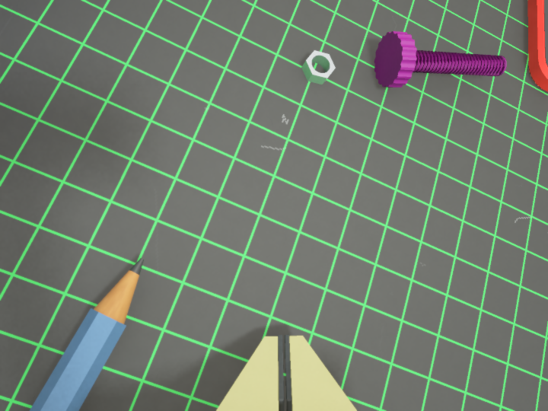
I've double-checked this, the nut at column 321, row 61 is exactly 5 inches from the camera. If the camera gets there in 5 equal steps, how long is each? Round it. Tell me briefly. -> It works out to 1 inch.
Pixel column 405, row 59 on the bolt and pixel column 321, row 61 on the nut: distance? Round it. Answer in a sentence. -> The vector from pixel column 405, row 59 on the bolt to pixel column 321, row 61 on the nut has a length of 1 inch.
